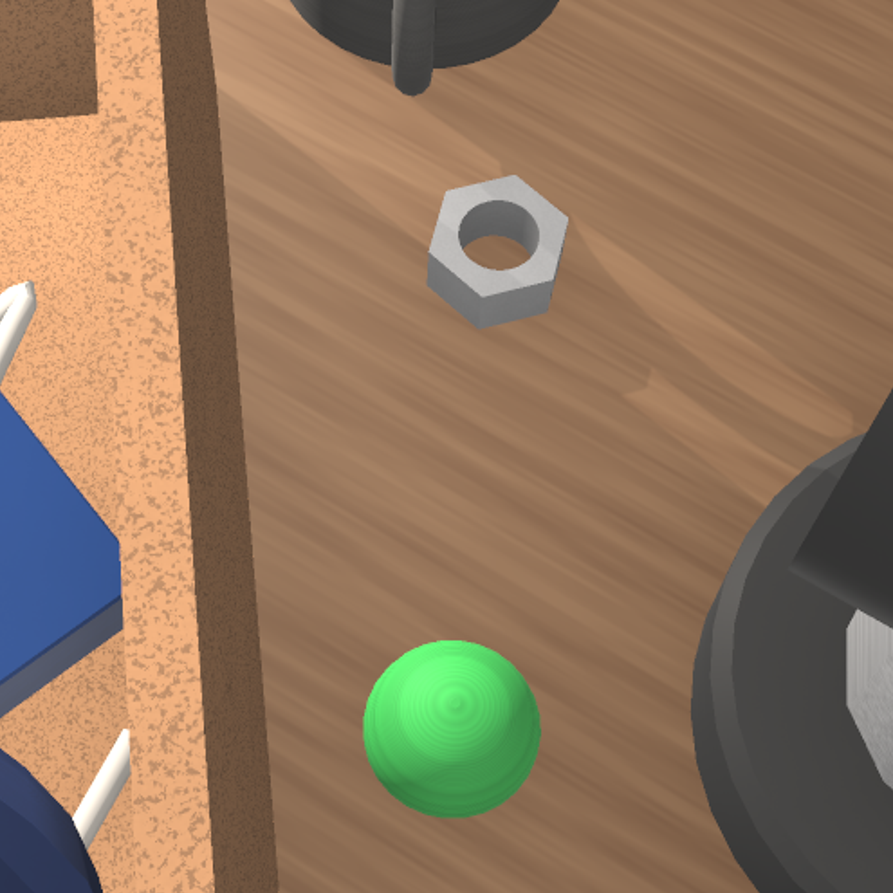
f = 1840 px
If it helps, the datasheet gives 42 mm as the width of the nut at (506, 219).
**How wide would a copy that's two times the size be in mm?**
84 mm

